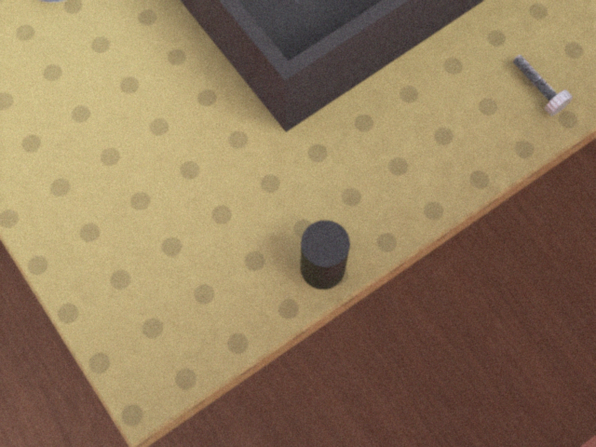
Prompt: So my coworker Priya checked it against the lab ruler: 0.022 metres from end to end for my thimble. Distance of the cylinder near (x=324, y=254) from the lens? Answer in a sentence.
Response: Its depth is about 0.537 metres.

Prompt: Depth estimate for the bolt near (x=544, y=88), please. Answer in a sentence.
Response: I'd say 0.62 metres.

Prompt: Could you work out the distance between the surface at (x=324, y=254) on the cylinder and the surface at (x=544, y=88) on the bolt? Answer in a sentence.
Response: They're about 0.208 metres apart.

